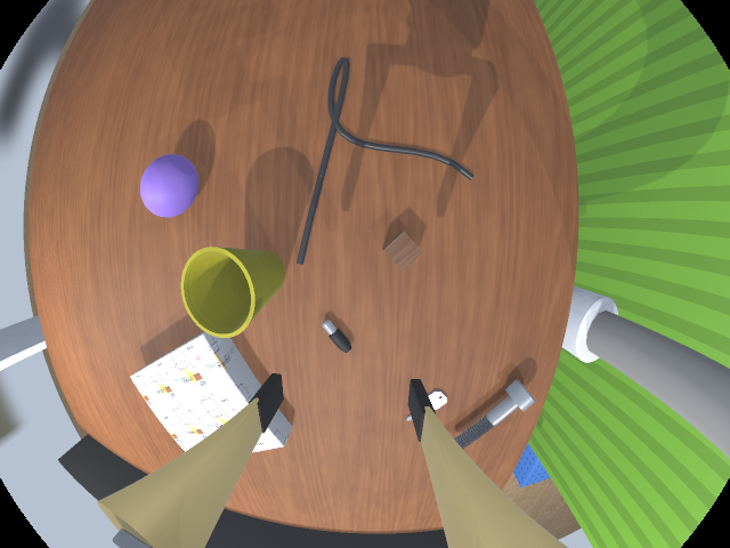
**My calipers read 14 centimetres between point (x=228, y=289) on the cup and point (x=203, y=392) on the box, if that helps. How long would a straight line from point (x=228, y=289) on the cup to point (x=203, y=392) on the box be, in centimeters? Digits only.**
14

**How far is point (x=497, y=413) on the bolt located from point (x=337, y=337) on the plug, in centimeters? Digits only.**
21.4

